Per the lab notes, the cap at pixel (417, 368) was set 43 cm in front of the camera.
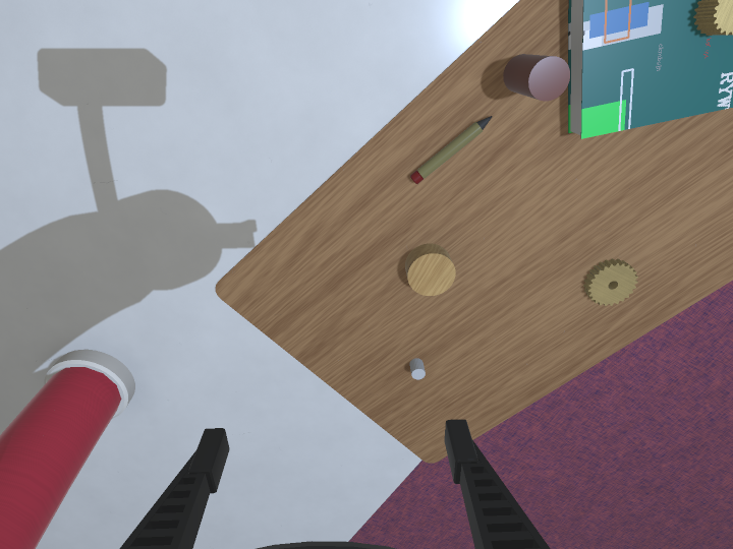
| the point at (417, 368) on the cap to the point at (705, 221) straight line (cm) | 28 |
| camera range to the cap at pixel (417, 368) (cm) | 43 |
